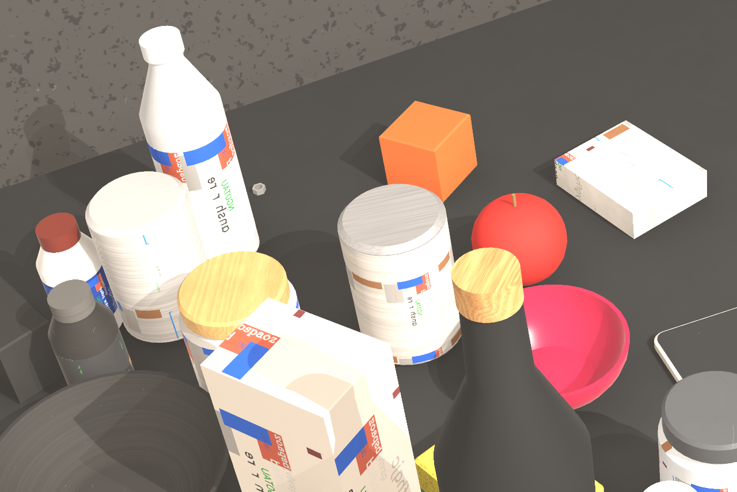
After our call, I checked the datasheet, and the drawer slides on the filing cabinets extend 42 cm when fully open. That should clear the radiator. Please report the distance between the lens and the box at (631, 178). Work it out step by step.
Real size ~ 9.5 cm
Edge pixels: (583, 143), (680, 211)
Size in the image = sqrt((680 - 583)**2 + (211 - 143)**2) = 118 px
Focal length ~ 1450 px
Depth = focal length * real size / size in the image = 1450 * 9.5 / 118 = 116.7 cm
